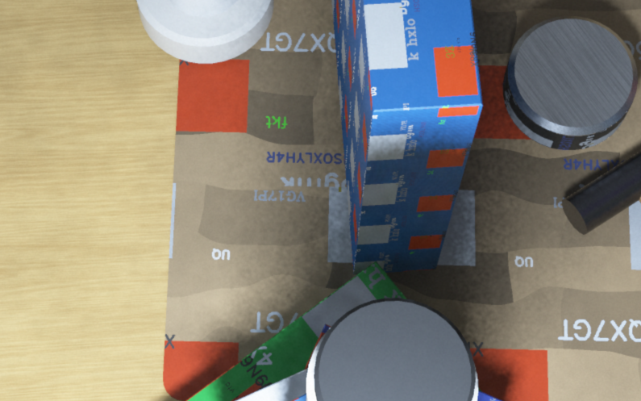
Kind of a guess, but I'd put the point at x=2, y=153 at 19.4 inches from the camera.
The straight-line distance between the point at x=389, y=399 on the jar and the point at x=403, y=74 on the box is 7.3 inches.
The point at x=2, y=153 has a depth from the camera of 42.1 inches.
